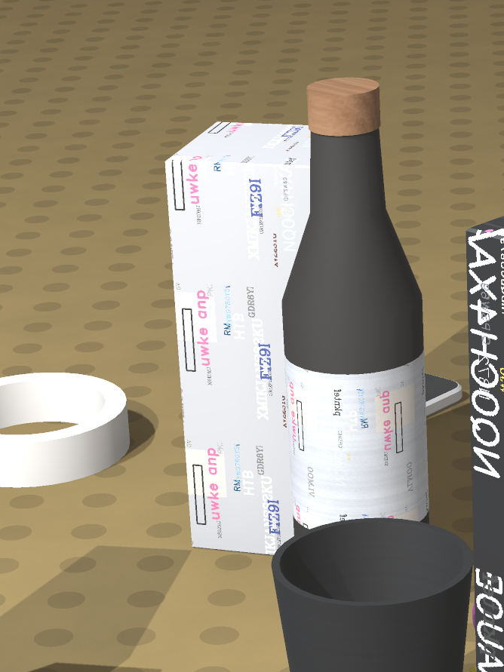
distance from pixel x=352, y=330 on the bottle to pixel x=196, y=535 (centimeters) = 16.9
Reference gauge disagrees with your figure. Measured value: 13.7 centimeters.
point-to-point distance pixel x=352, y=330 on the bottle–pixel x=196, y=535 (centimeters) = 13.7
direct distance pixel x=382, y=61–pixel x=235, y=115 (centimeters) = 15.8
